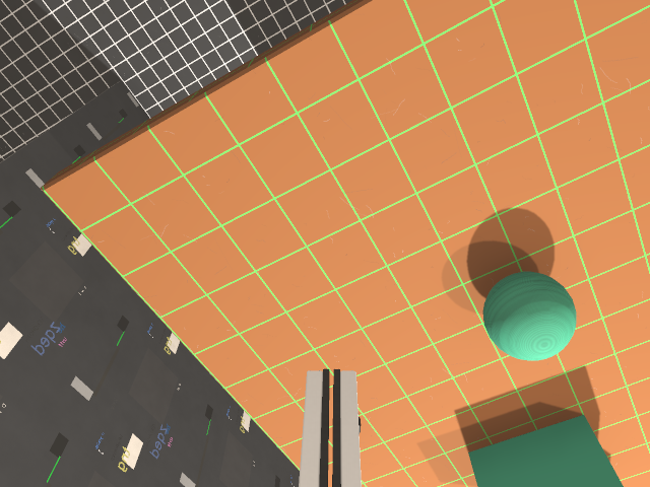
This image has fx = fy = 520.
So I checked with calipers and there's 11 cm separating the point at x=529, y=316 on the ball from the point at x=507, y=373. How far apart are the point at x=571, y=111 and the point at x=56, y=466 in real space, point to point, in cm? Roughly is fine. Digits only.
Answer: 62
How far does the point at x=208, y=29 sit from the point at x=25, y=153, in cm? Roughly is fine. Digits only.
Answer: 48
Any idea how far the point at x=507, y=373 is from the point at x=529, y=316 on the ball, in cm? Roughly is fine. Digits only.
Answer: 11
